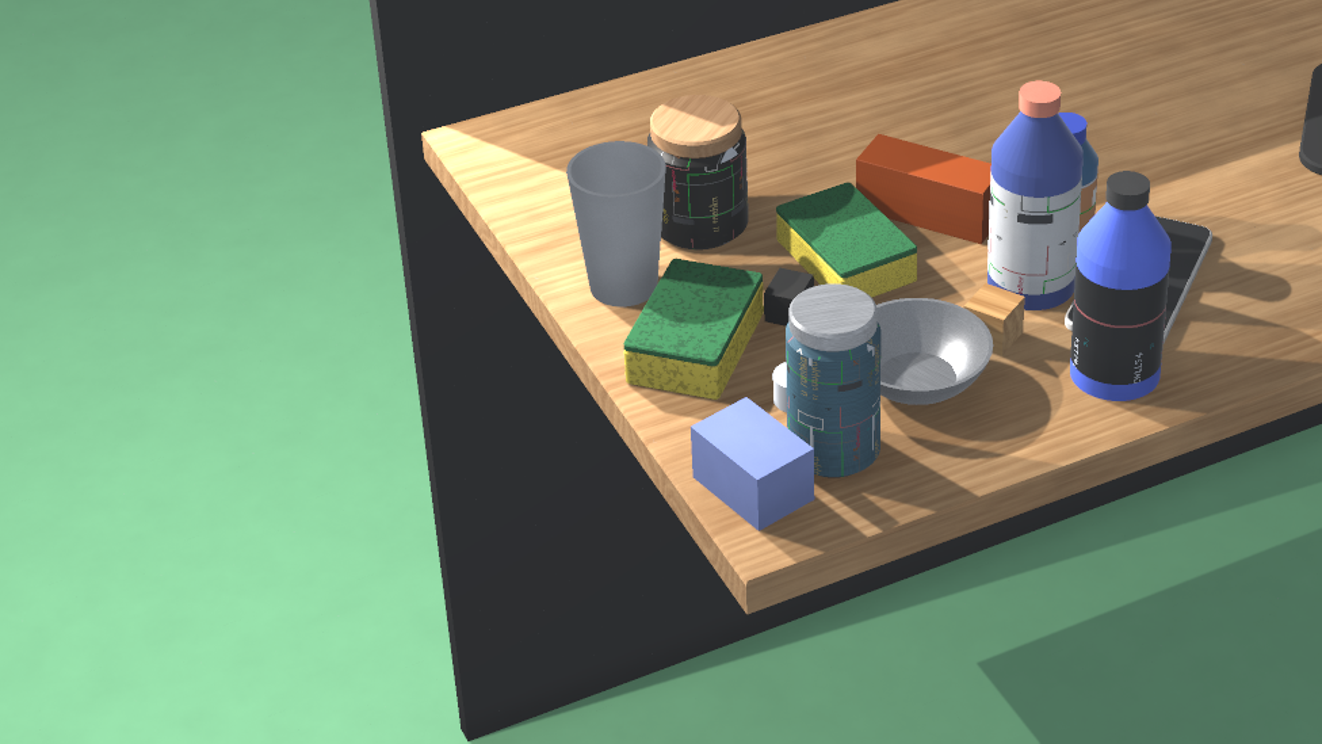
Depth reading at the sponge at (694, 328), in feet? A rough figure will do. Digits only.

6

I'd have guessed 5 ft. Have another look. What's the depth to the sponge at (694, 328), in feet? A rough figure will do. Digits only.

6

